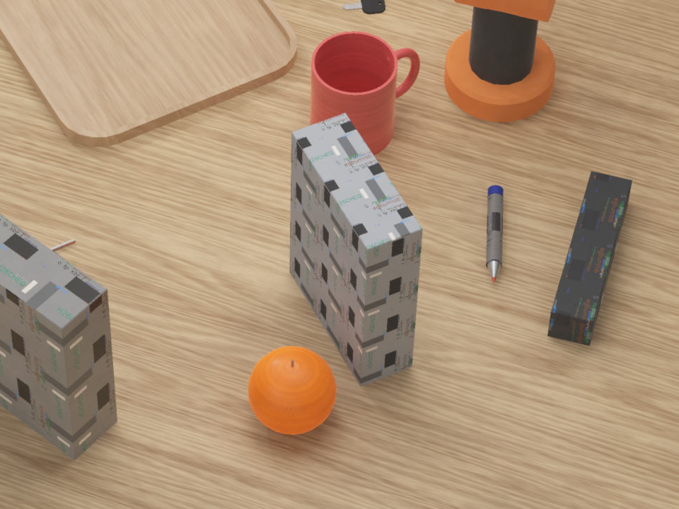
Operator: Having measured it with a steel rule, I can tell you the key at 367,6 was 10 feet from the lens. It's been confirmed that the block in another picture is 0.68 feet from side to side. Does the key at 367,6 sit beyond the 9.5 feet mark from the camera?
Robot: yes
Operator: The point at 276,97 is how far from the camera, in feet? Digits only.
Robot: 9.7
